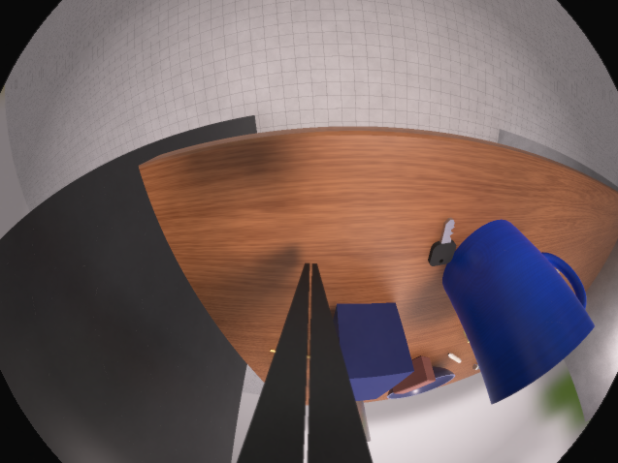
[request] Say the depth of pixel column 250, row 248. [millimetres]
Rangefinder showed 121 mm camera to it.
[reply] 121 mm
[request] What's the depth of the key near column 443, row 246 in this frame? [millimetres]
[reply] approx. 113 mm
